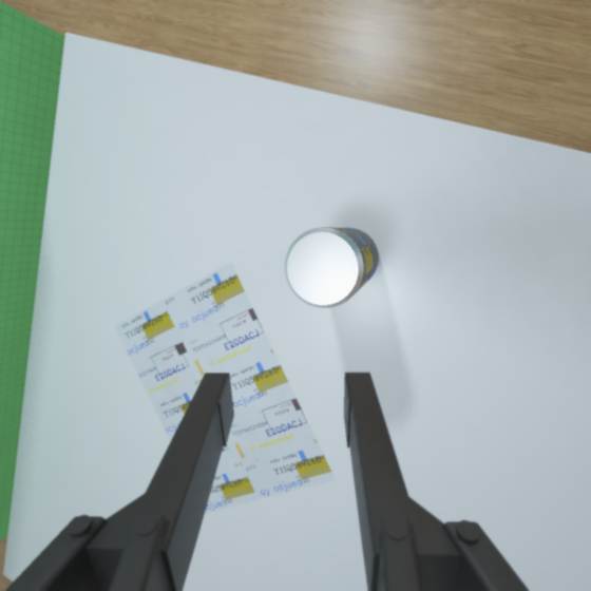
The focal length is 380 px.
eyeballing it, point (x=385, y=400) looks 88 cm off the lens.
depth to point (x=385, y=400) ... 43.1 cm
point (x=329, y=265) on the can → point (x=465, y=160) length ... 18.6 cm
